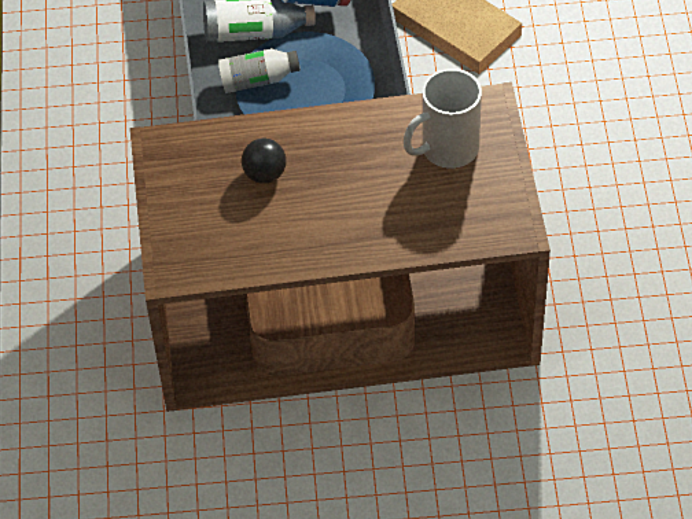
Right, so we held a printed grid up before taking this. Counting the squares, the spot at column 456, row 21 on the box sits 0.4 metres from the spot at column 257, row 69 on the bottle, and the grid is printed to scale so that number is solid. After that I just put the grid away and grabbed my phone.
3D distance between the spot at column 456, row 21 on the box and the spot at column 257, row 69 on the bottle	0.4 metres
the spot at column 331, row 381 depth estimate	3.59 metres
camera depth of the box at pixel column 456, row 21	4.01 metres
